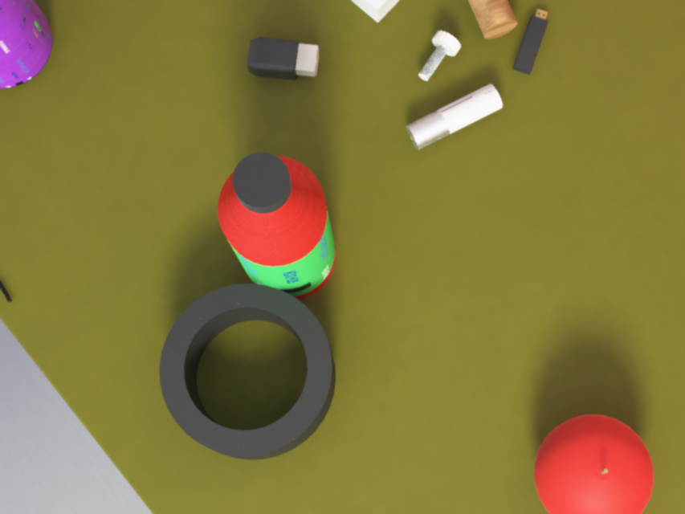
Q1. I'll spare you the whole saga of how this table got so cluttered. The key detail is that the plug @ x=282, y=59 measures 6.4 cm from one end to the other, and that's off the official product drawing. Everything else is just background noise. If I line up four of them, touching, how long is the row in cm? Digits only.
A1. 25.6

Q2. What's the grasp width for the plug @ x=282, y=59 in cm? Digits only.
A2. 3.6

